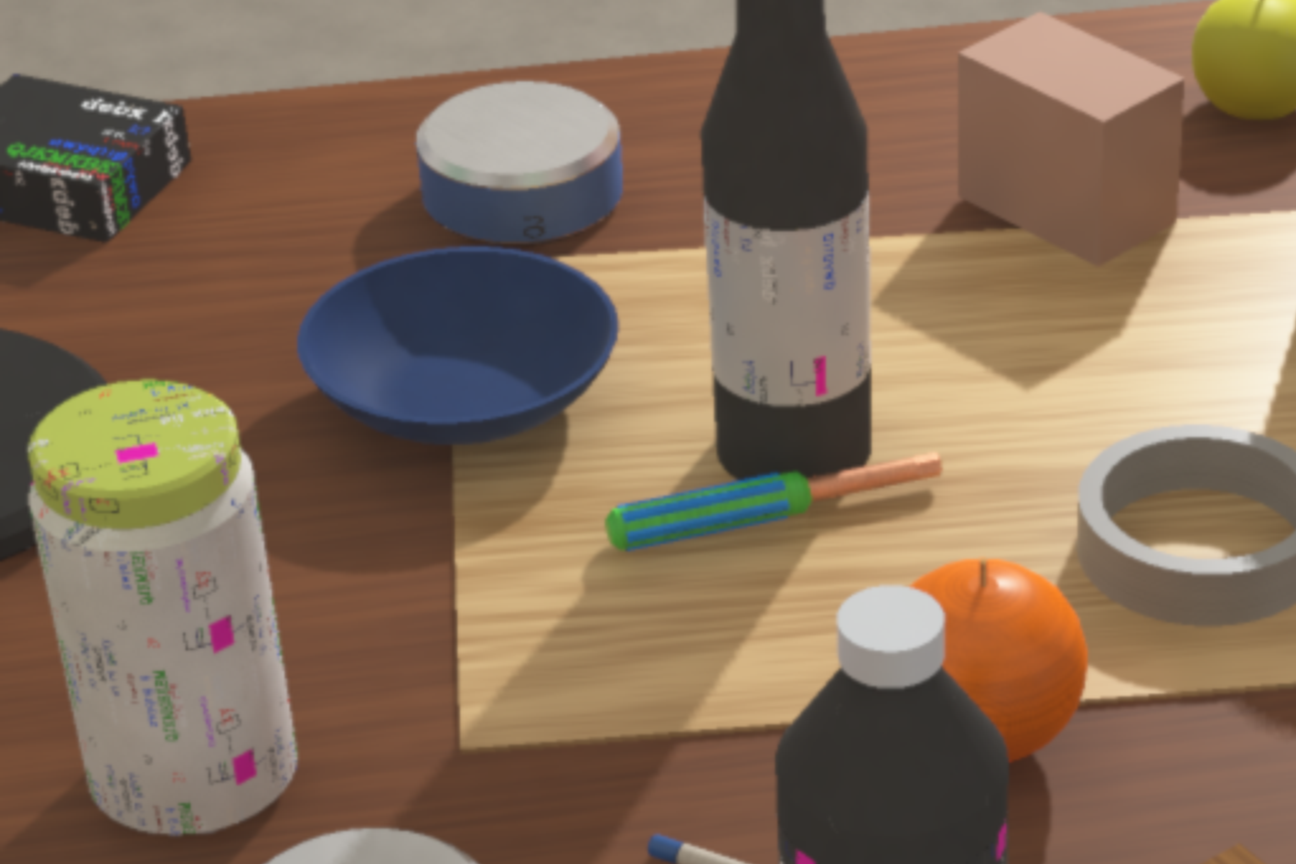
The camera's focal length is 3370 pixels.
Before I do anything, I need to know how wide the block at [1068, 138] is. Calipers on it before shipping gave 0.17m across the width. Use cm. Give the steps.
True size = 17.0 cm (from the question)
There's nothing to calculate: the width is 17.0 cm.
